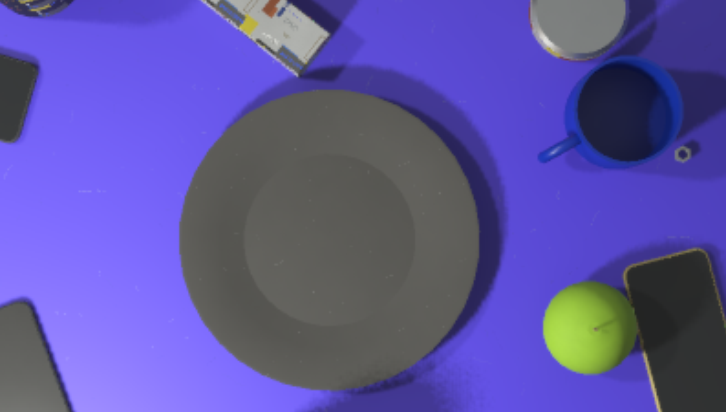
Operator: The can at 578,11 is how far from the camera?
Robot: 1.64 m
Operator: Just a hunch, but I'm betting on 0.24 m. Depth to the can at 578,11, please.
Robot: 1.64 m
